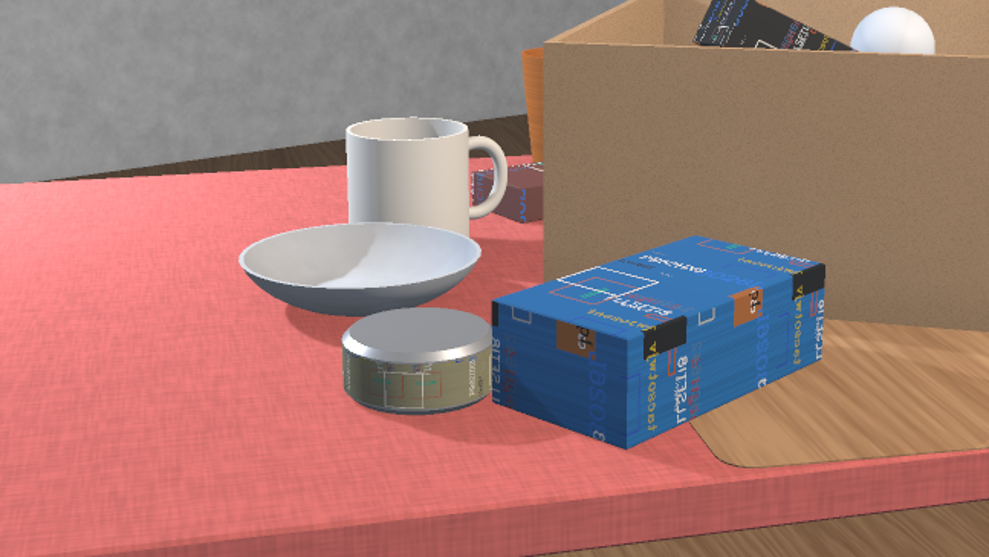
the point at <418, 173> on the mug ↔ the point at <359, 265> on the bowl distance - 3 inches
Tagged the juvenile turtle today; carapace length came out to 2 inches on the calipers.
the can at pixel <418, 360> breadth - 3 inches
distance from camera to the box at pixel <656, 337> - 29 inches
